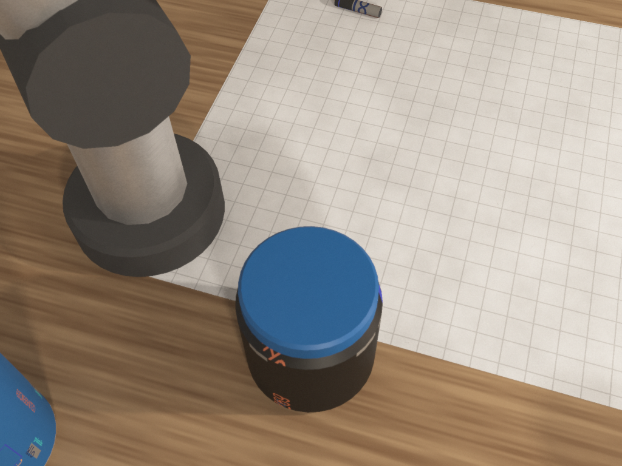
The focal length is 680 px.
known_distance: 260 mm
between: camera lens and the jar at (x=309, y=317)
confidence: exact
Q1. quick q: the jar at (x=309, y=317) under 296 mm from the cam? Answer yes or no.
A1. Yes.

